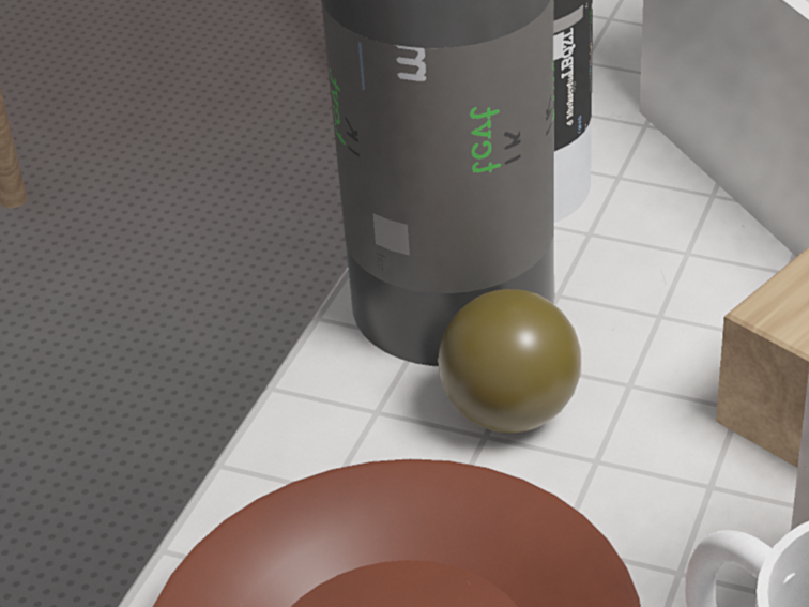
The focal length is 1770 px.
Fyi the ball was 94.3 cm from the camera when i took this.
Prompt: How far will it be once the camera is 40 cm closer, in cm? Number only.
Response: 54.3

